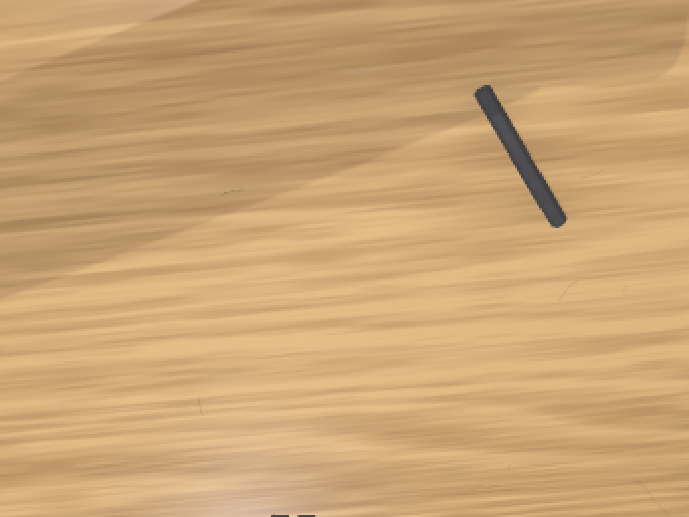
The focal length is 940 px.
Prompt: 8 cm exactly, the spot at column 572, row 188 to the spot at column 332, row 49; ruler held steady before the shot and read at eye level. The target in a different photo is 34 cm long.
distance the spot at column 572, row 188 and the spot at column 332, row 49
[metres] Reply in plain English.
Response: I get 0.08 meters.

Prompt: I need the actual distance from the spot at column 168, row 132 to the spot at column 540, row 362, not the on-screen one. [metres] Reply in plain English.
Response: It comes to 0.135 meters.

